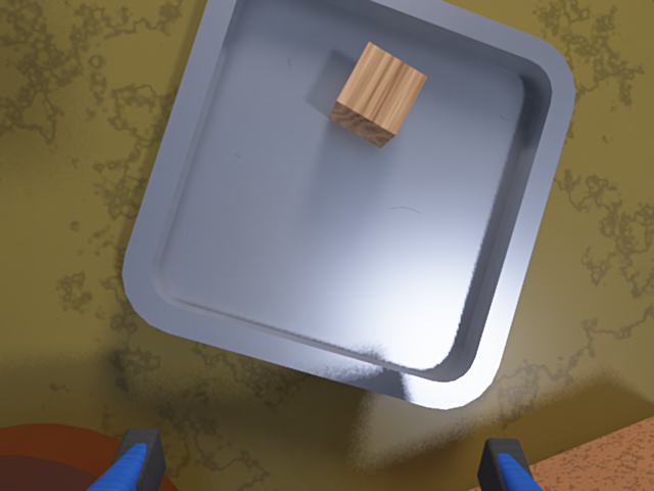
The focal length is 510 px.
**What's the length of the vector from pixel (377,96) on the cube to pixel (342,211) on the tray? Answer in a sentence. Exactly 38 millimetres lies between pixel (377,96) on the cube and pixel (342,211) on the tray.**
From pixel (377,96) on the cube to pixel (342,211) on the tray it is 38 millimetres.

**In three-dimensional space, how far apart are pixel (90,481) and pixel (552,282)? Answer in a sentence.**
The distance from pixel (90,481) to pixel (552,282) is 156 millimetres.

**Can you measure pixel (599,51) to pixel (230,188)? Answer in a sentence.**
A string stretched from pixel (599,51) to pixel (230,188) would measure 138 millimetres.

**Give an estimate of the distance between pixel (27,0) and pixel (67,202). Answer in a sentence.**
A string stretched from pixel (27,0) to pixel (67,202) would measure 63 millimetres.

